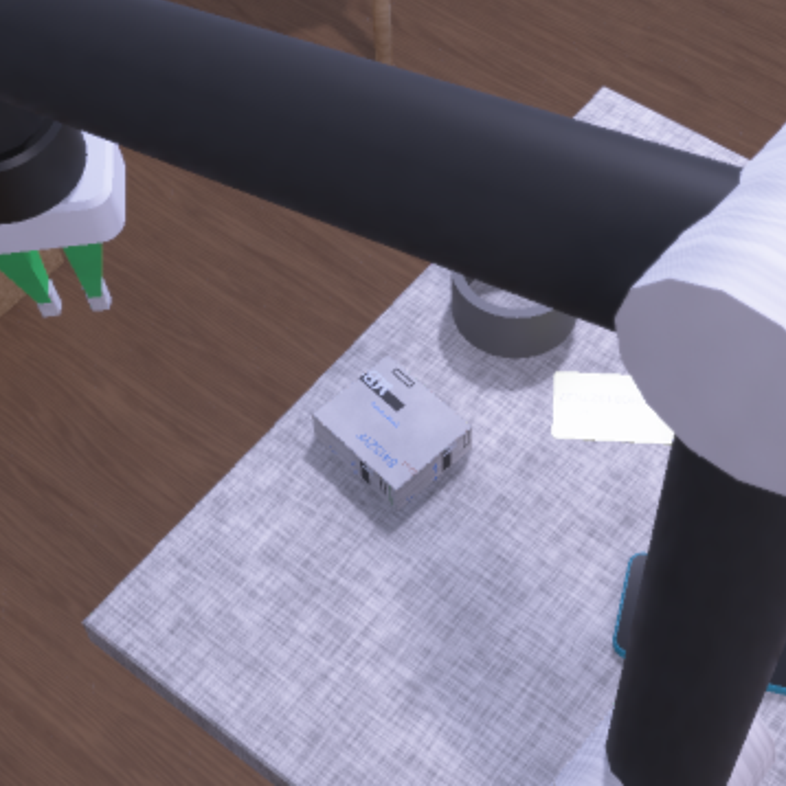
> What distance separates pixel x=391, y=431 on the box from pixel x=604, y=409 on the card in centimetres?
15 cm
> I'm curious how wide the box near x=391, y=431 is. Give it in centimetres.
8.5 cm
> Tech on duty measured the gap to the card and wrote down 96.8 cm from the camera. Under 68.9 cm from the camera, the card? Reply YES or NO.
NO
